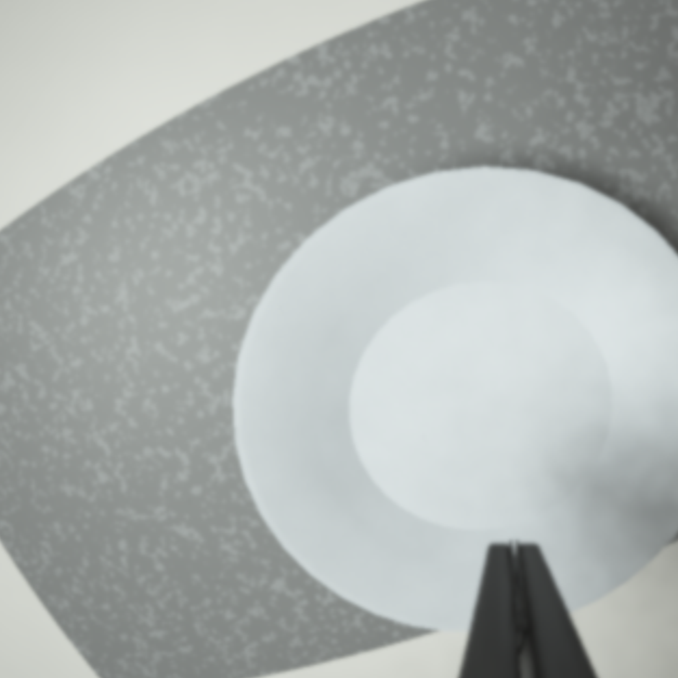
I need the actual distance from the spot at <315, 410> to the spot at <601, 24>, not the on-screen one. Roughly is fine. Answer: Somewhere around 15 centimeters.
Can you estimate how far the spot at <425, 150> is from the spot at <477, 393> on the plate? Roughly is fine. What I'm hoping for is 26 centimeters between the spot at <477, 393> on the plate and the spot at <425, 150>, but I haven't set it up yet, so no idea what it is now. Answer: Around 8 centimeters, point to point.
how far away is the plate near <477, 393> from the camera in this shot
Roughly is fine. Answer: Maybe 18 centimeters.
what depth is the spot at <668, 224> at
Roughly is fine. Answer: 16 centimeters, roughly.
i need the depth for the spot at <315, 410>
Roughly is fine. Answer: 19 centimeters.
